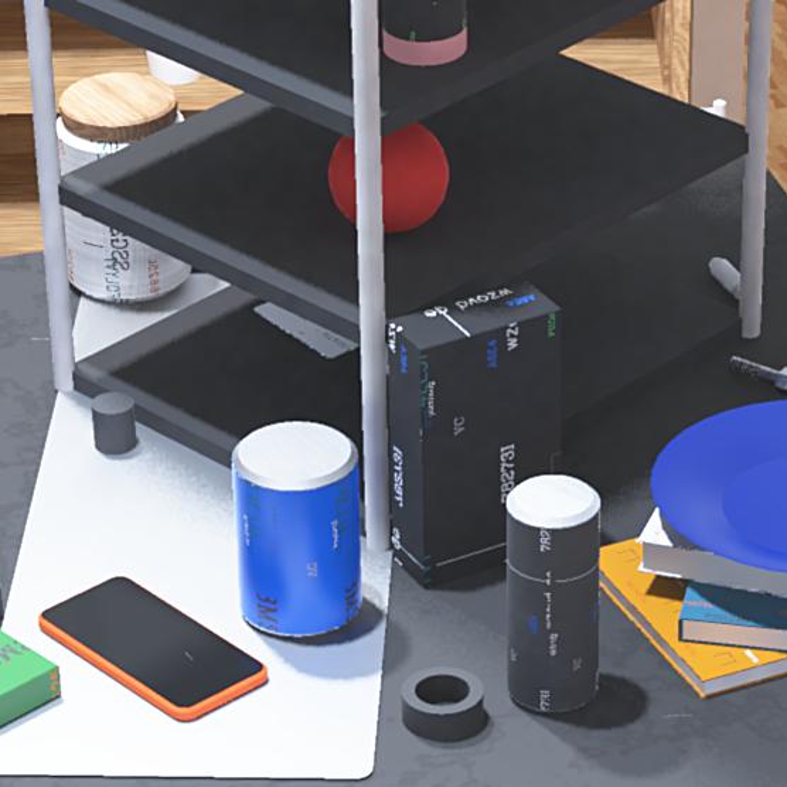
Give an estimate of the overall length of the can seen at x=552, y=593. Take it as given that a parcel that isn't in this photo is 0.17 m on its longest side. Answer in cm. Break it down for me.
Distance from the camera ~ 223.0 cm
Edges: (553, 476), (553, 712)
Span in pixels = 712 - 476 = 236 px
Focal length ~ 3900 px
True span = distance from the camera * span in pixels / focal length = 223.0 * 236 / 3900 = 13.5 cm
